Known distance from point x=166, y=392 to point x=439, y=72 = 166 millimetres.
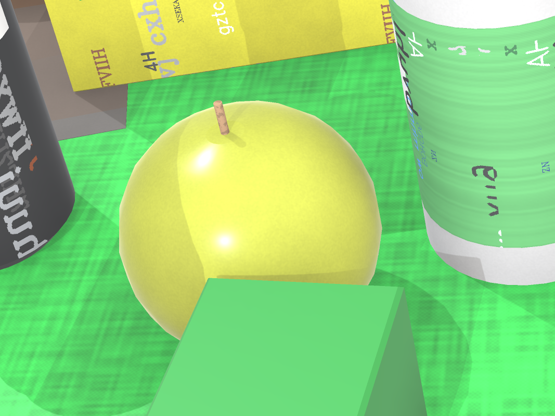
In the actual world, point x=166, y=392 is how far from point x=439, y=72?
166 millimetres

